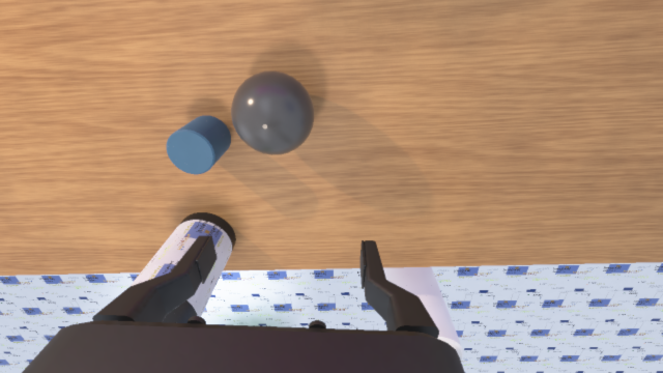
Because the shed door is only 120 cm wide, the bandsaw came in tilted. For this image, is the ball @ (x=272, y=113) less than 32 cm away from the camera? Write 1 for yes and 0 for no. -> 1
